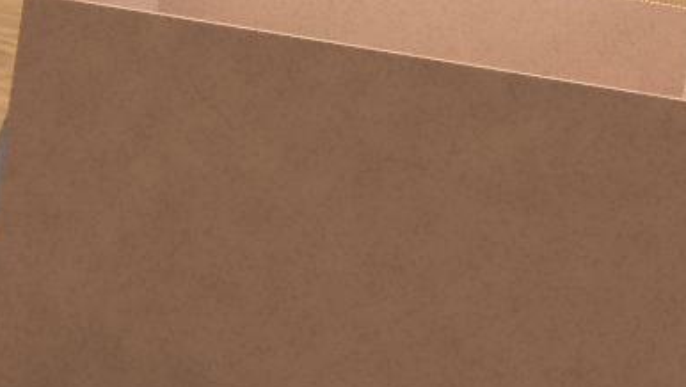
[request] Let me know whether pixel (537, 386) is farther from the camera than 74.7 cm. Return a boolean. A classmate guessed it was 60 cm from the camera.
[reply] True
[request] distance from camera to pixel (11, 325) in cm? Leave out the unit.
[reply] 90.2
